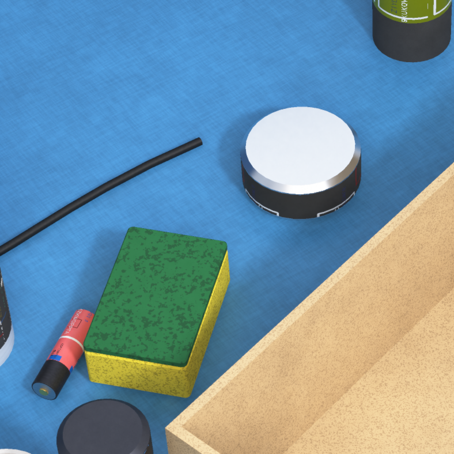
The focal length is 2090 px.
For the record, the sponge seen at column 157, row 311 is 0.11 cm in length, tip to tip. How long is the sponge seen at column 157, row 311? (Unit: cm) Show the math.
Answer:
0.11 cm can't be right, so I'll go by the picture.
Distance: about 138.5 cm
Opposite edges: (130, 388), (183, 234)
Apparent size = sqrt((183 - 130)^2 + (388 - 234)^2) = 163 px
True size = distance * apparent size / focal length = 138.5 * 163 / 2090 = 10.8 cm
